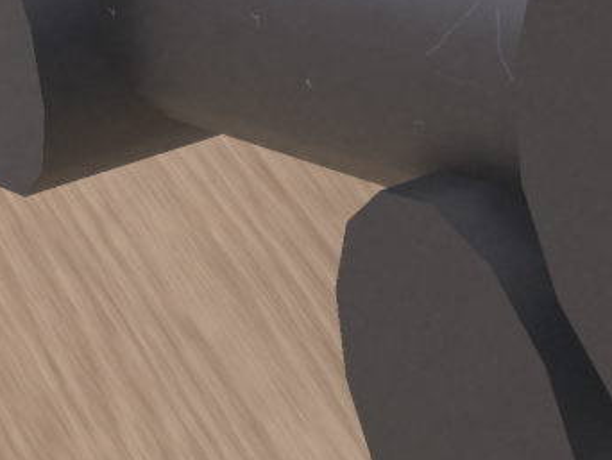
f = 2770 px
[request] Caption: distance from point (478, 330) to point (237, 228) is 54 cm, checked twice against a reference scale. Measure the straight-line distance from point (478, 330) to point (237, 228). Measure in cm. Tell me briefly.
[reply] 54 cm, as you mentioned.
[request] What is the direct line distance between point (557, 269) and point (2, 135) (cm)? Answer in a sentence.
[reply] I get 28.9 cm.
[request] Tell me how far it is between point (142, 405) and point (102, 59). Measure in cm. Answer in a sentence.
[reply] It comes to 30 cm.
